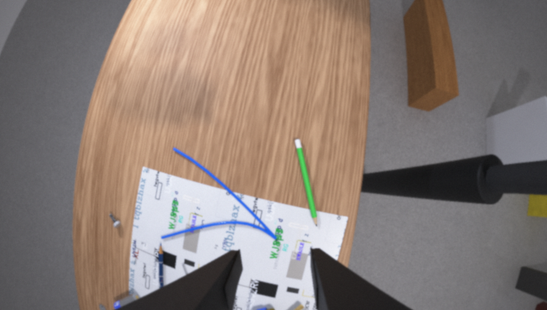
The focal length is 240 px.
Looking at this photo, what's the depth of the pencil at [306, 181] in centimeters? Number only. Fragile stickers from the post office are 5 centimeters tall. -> 32
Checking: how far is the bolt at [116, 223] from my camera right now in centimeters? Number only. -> 32.5
